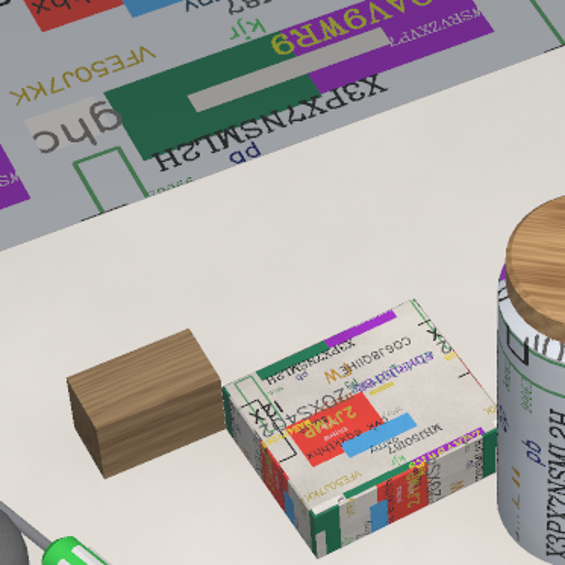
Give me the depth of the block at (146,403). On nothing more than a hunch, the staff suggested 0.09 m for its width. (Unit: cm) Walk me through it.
Actual size ≈ 5.8 cm
Opposite edges: (78, 431), (215, 374)
Size in pixels = √((215 - 78)² + (431 - 374)²) = 148 px
Focal length ≈ 3170 px
Depth = focal length · actual size / size in pixels = 3170 · 5.8 / 148 = 124.2 cm
